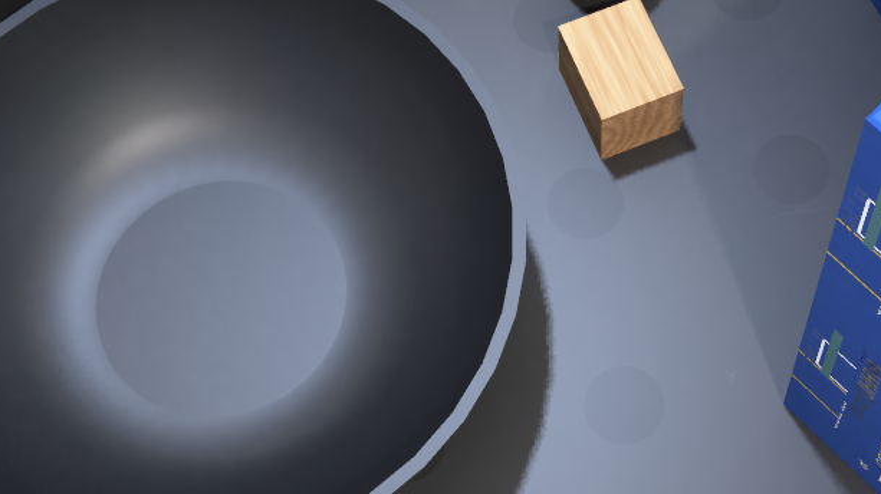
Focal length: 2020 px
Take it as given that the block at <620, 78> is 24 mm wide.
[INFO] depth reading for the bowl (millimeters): 469
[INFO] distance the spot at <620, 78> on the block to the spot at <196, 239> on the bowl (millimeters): 105
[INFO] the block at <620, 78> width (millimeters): 24
